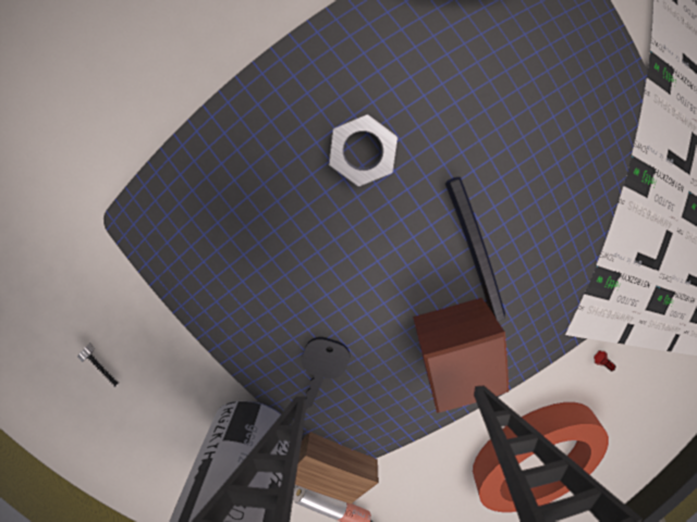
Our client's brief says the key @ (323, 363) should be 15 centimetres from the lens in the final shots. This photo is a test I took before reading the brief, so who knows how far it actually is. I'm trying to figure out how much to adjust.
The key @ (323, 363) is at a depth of 18.6 centimetres.
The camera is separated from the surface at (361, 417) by 20.4 centimetres.
